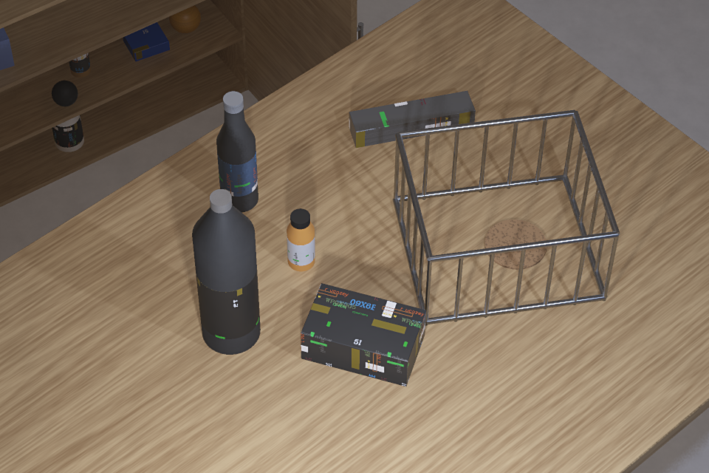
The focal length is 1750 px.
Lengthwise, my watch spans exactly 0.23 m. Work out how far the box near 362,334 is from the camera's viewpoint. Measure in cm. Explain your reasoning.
Physical size ≈ 16.9 cm
Edges: (306, 319), (418, 349)
Size in pixels = √((418 − 306)² + (349 − 319)²) = 116 px
Distance = focal length × physical size ÷ size in pixels = 1750 × 16.9 ÷ 116 = 255.0 cm
